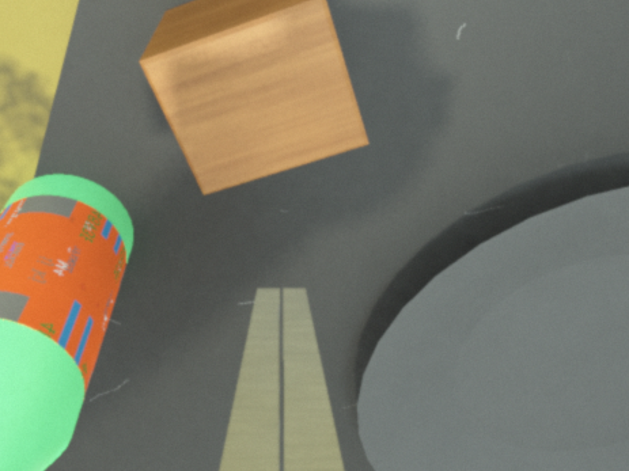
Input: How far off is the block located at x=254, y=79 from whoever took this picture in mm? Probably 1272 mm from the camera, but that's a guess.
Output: 156 mm.
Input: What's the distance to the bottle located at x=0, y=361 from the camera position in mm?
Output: 153 mm.
